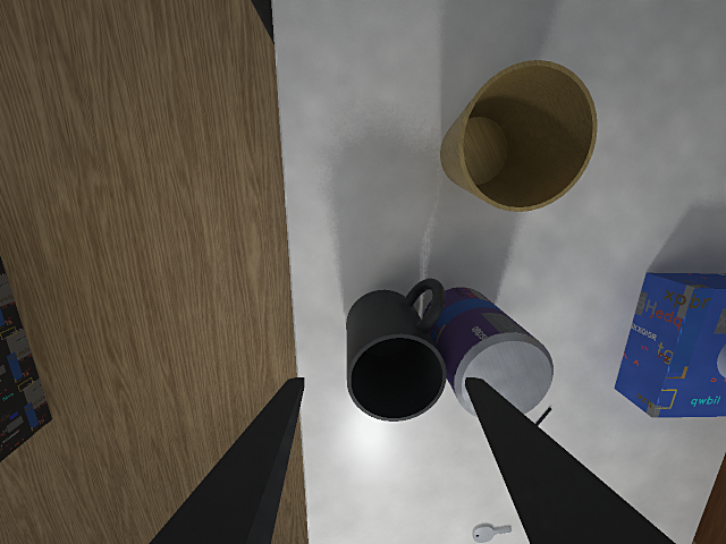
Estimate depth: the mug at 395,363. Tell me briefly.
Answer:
The mug at 395,363 is at a depth of 0.323m.
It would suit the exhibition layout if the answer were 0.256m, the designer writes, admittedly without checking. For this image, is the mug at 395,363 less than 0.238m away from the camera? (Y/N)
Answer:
N.
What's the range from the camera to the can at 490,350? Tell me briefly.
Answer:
The depth at the can at 490,350 is 0.224m.
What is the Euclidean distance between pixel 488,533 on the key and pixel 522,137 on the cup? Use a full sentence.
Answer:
The segment joining pixel 488,533 on the key and pixel 522,137 on the cup has a length of 0.478m.
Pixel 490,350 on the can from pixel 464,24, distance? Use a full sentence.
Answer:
The direct distance between pixel 490,350 on the can and pixel 464,24 works out to 0.262m.
